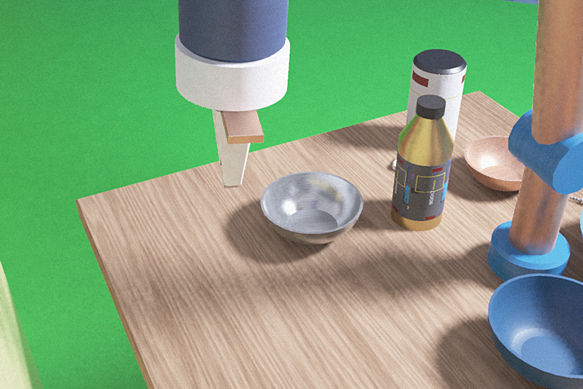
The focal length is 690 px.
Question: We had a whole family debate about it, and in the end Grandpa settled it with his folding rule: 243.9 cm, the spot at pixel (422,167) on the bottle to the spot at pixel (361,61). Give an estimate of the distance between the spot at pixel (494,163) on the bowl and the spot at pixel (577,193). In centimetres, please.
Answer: 10.5

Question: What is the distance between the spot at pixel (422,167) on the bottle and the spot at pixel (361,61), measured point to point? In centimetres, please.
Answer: 243.9

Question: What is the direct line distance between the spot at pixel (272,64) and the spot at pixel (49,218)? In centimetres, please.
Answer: 194

